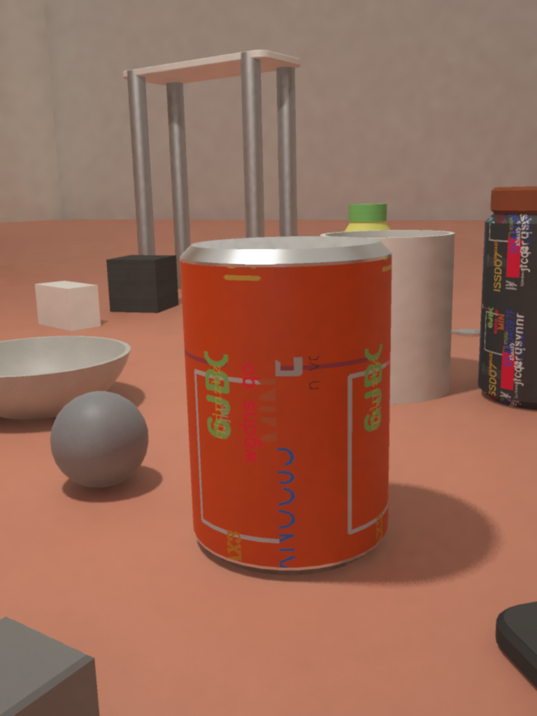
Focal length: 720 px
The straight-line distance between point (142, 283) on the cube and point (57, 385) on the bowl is 16.3 in.
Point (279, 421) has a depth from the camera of 9 in.
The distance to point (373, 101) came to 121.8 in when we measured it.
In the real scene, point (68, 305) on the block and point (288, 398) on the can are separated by 20.4 in, point to point.
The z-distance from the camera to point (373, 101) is 121.8 in.
